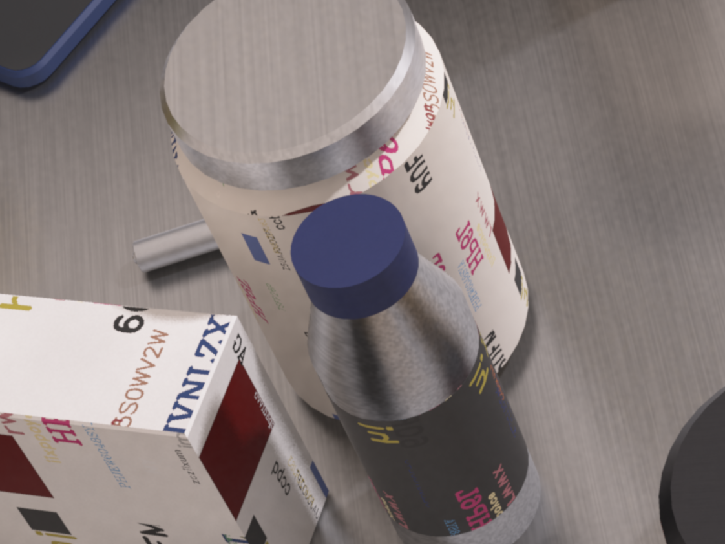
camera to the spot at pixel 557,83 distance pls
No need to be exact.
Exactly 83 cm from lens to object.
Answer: 83 cm.
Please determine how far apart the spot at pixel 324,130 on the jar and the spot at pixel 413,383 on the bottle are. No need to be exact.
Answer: 7 cm.
